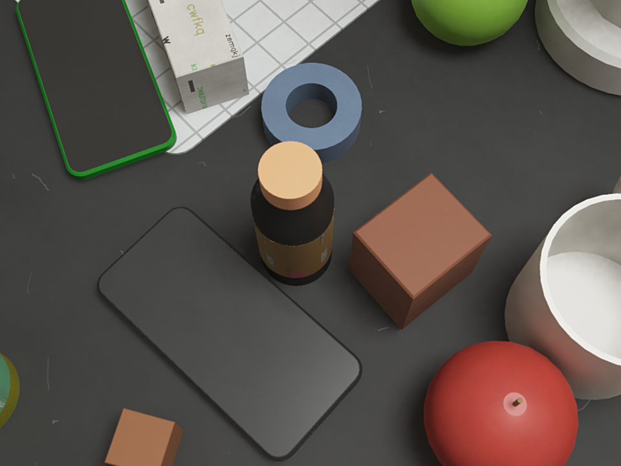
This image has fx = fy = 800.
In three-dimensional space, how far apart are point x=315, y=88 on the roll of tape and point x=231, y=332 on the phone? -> 16.4 centimeters.
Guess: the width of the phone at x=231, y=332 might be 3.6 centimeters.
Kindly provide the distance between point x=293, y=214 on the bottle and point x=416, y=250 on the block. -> 7 centimeters.
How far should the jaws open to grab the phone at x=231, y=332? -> 7.3 centimeters.
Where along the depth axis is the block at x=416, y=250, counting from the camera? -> 41 centimeters.
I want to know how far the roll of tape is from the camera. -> 50.2 centimeters.
